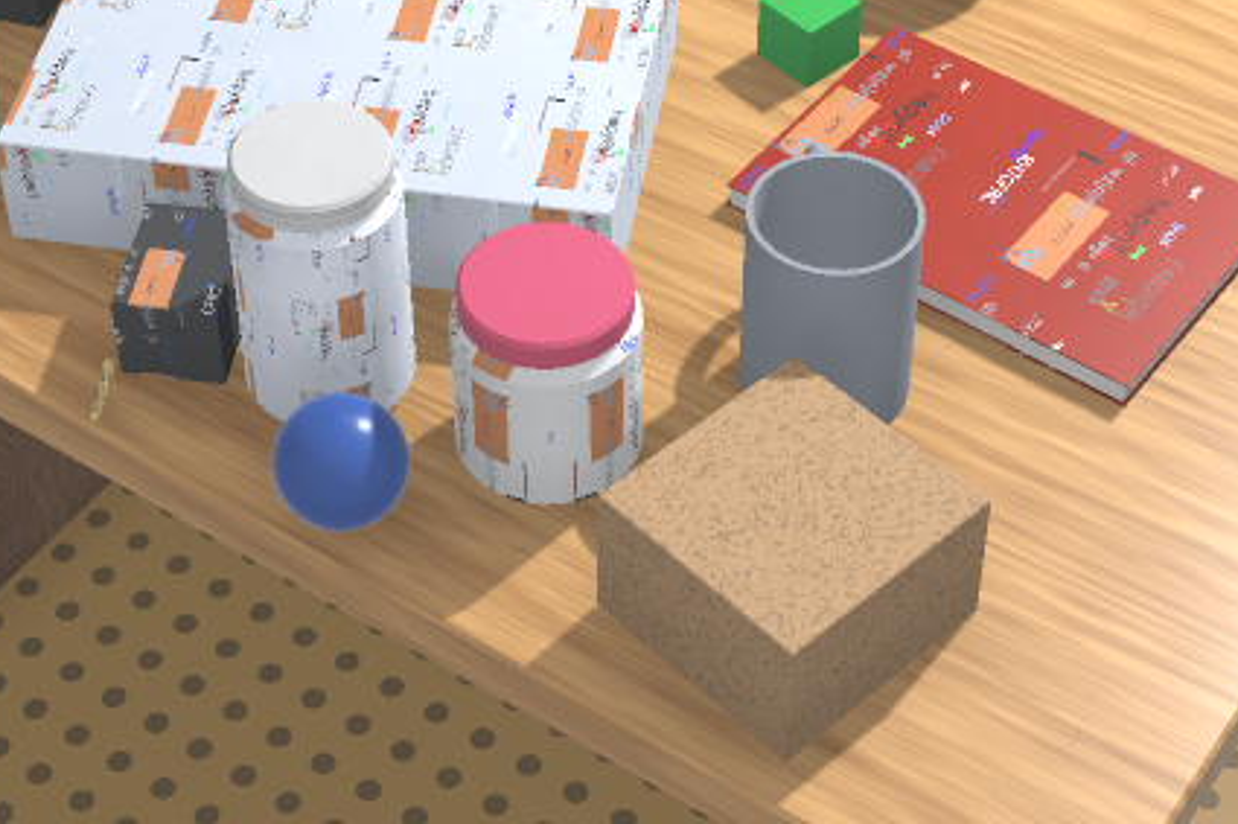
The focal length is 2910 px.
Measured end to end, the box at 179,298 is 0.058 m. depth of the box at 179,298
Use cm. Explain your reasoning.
Real size = 5.8 cm (from the question)
Opposite edges: (170, 375), (187, 207)
Size in the image = √((187 - 170)² + (375 - 207)²) = 169 px
Depth = focal length · real size / size in the image = 2910 · 5.8 / 169 = 99.9 cm
